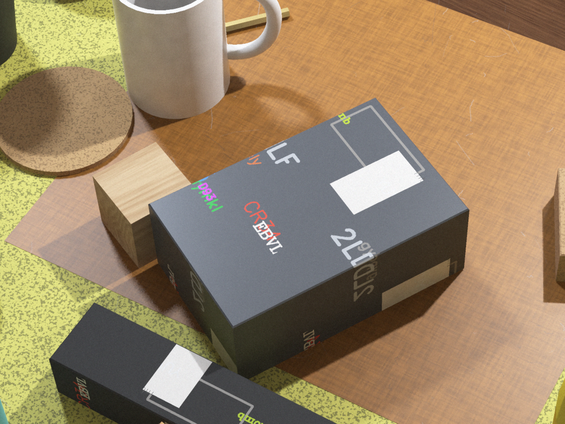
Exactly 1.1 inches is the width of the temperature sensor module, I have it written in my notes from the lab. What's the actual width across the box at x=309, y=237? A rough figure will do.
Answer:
5 inches
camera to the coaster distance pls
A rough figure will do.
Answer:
41 inches
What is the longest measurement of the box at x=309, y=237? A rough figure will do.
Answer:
7 inches
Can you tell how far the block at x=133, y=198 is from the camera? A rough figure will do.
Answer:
38 inches
